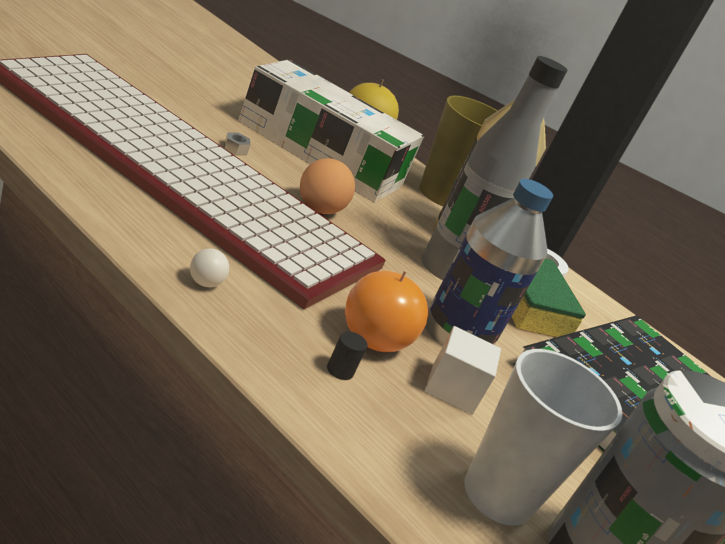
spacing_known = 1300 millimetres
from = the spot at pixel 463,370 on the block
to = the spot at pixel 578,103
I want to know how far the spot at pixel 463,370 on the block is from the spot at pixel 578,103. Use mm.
1300 millimetres
